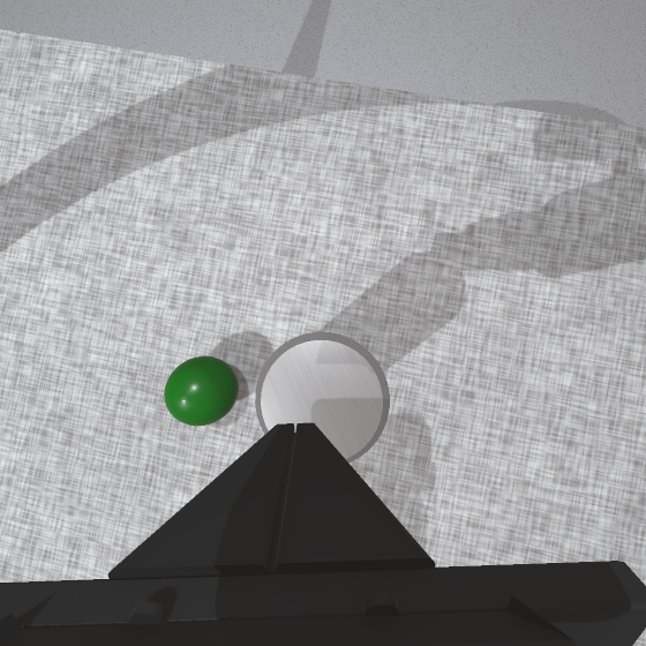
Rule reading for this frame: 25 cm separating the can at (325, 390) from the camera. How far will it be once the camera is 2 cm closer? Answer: 23 cm
